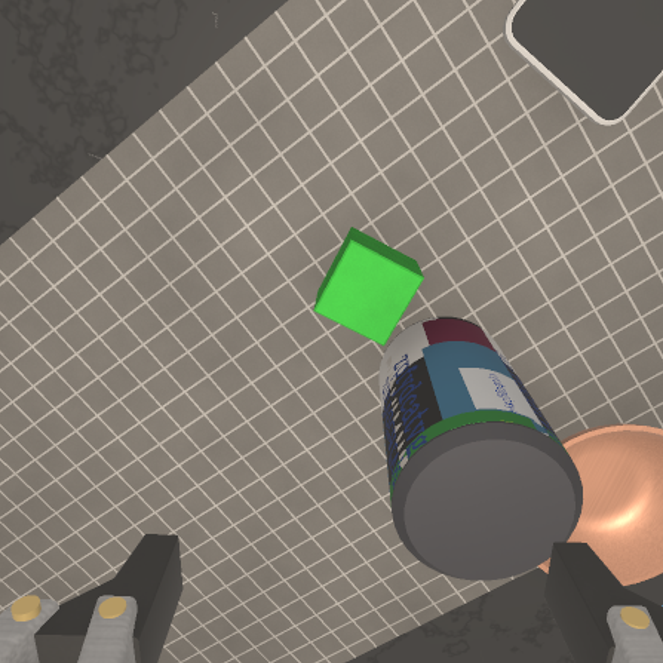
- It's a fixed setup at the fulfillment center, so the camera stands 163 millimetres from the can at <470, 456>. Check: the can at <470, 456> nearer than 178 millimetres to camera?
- Yes
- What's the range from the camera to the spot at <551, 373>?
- 266 millimetres
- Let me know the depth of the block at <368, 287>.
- 223 millimetres
